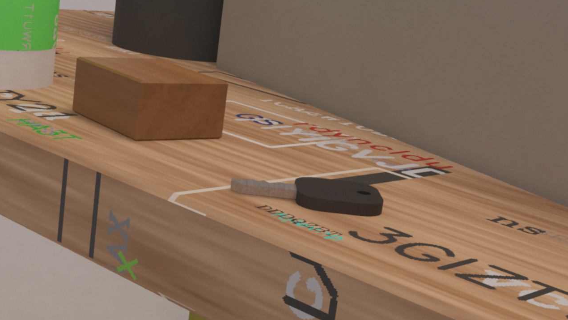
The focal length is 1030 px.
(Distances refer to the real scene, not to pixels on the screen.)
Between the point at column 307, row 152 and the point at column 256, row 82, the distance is 14.2 cm.
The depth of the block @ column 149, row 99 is 33.1 cm.
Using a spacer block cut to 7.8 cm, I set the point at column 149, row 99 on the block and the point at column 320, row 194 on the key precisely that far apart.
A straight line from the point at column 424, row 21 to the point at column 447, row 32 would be 1.4 cm long.
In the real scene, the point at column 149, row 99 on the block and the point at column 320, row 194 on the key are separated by 7.8 cm, point to point.
